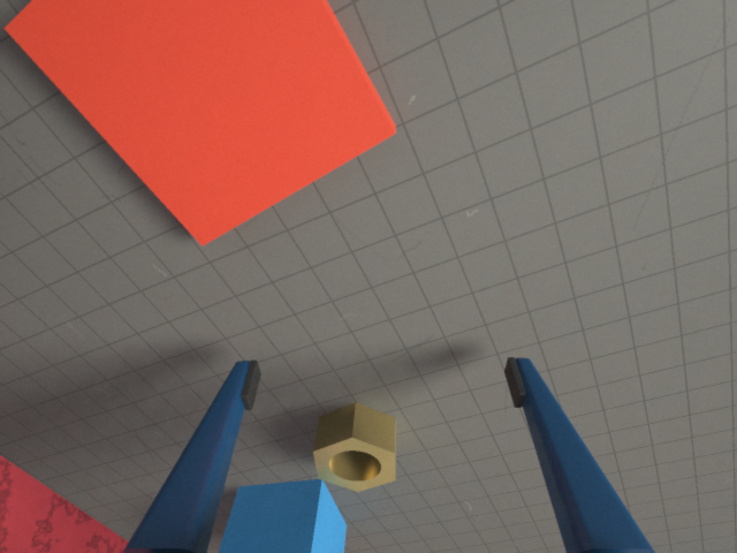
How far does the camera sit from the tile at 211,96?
0.106 m
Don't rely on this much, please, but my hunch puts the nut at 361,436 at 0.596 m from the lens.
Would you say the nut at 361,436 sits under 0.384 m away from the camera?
Yes
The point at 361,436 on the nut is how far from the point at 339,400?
0.018 m
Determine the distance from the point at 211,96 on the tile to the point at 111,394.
0.141 m
